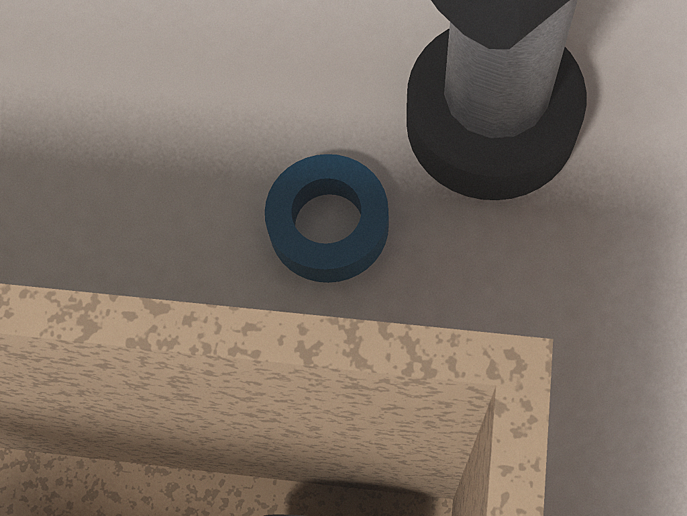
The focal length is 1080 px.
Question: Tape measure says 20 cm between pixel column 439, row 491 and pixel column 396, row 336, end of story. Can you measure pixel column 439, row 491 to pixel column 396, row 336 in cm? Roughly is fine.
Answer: 20 cm

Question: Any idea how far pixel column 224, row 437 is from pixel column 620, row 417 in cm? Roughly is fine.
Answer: 19 cm

